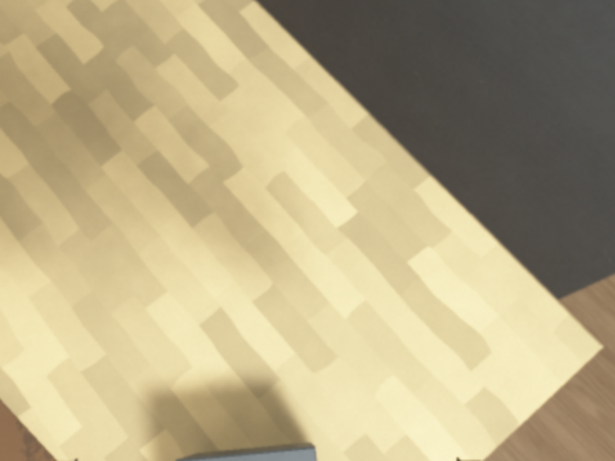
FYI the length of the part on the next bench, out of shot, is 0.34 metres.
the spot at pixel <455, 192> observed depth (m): 0.639
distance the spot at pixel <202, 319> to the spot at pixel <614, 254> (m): 0.355
